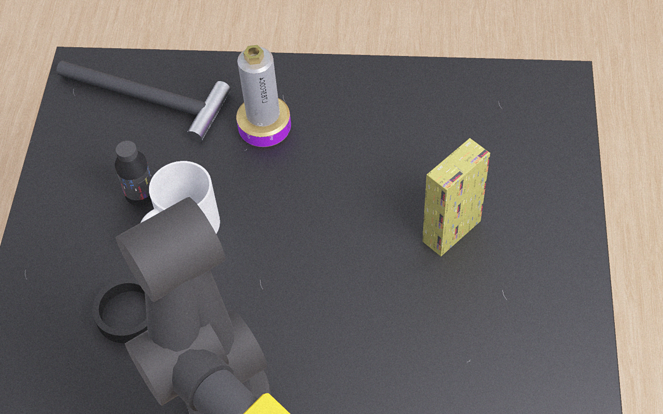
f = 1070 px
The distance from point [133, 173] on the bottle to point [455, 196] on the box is 0.48 metres.
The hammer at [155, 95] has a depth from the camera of 1.75 metres.
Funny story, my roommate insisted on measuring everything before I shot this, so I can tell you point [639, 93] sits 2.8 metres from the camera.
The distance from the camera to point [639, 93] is 2.8 metres.
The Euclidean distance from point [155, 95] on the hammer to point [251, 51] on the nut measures 0.23 metres.
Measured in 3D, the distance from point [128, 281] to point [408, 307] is 0.4 metres.
